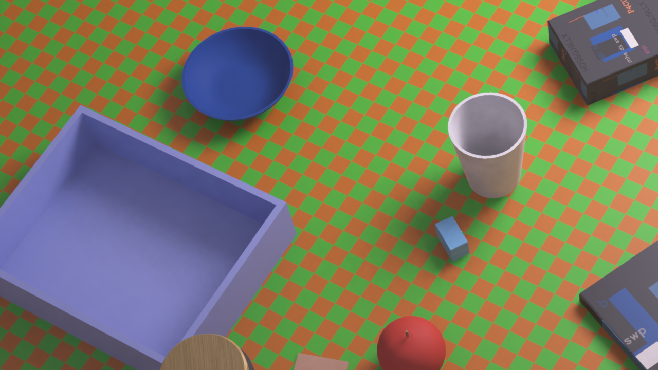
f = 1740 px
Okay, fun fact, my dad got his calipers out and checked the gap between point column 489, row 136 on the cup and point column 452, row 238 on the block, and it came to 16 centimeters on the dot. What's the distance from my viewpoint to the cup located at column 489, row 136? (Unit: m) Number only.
2.37

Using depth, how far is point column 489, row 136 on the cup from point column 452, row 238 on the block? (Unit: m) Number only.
0.16

